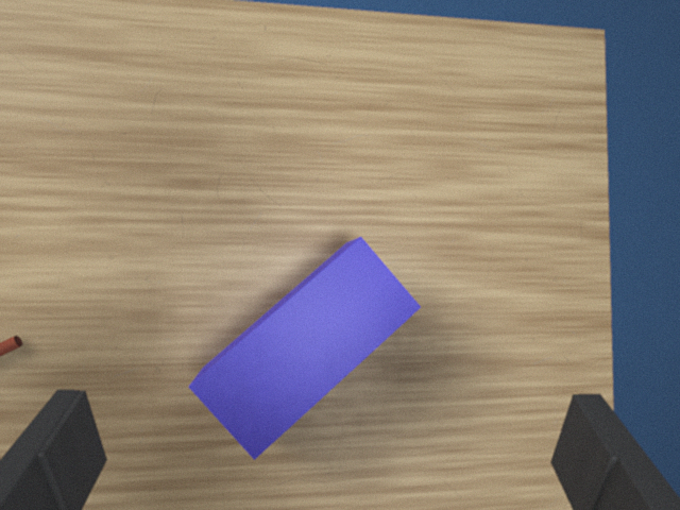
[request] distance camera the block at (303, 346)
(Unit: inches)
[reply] about 8 inches
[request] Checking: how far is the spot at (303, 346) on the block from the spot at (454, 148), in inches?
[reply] about 5.5 inches
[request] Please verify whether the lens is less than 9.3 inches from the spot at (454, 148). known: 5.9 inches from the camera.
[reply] yes
